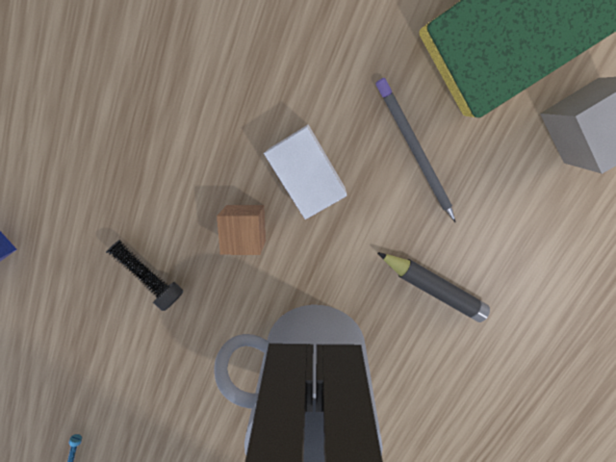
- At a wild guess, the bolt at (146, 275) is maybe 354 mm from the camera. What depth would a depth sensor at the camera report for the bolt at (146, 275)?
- About 337 mm.
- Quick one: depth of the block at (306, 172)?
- Depth: 292 mm.
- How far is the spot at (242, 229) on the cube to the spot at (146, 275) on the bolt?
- Around 99 mm.
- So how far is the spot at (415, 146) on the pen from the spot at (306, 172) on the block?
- Close to 86 mm.
